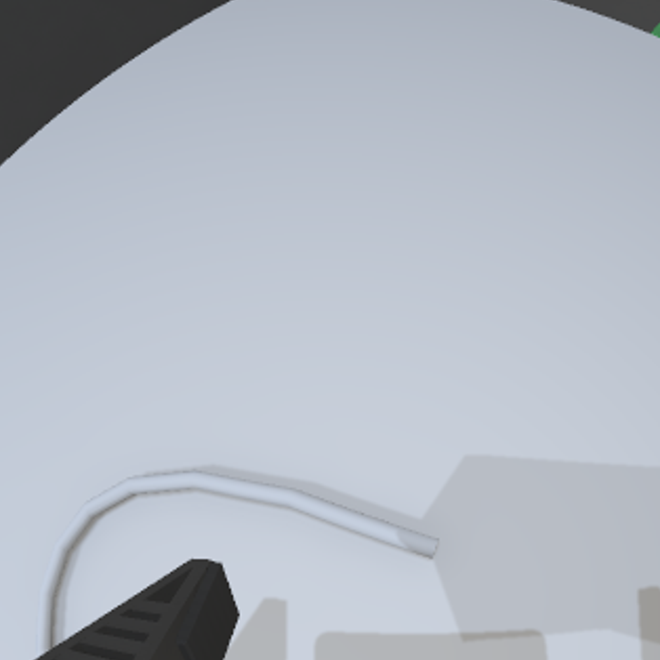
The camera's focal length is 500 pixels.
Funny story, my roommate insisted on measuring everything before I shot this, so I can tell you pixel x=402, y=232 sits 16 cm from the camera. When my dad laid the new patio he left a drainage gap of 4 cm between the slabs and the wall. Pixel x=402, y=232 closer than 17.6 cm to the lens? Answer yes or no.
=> yes
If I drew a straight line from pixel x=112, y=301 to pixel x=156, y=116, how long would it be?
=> approx. 11.6 cm
